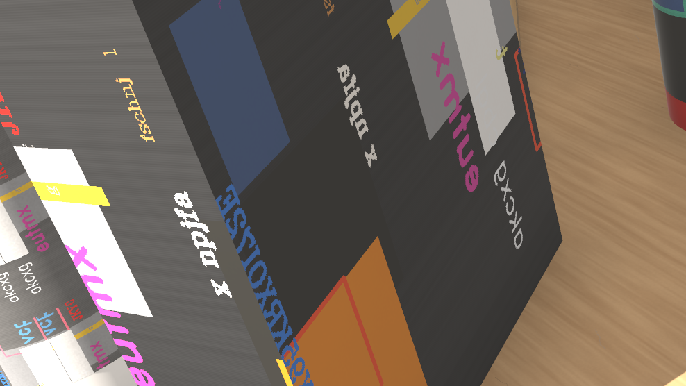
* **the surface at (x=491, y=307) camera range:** 35.9 centimeters
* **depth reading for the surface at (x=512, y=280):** 37.1 centimeters
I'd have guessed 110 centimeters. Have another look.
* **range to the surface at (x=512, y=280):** 37.1 centimeters
